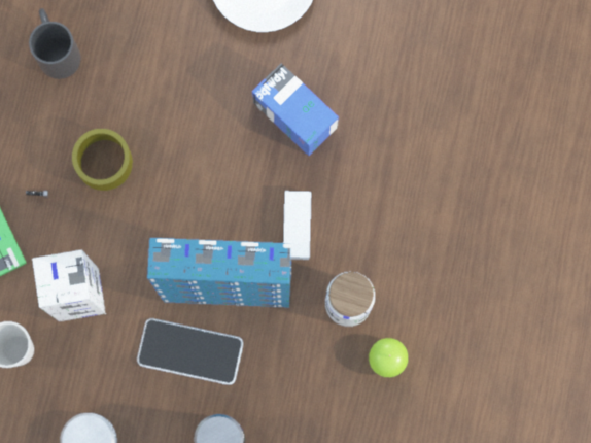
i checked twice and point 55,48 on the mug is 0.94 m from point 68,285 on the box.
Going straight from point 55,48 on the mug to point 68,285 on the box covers 0.94 m.
